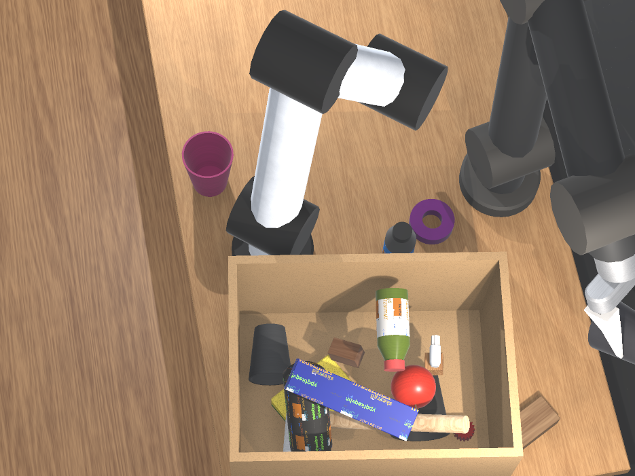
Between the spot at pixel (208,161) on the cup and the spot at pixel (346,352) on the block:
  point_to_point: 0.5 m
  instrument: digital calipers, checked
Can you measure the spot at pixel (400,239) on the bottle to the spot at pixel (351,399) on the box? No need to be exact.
0.4 m

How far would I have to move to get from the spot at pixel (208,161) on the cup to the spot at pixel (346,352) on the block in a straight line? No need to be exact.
0.5 m

